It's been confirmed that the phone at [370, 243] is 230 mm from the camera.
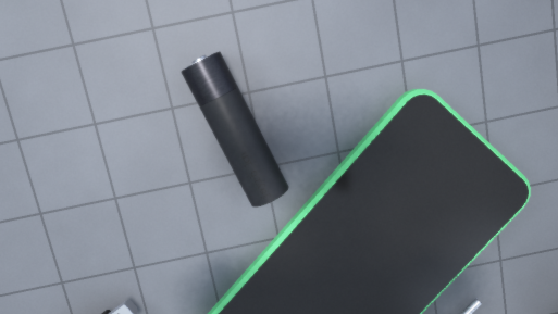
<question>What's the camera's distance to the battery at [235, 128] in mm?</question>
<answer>around 204 mm</answer>
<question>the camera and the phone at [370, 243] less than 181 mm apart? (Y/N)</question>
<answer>N</answer>
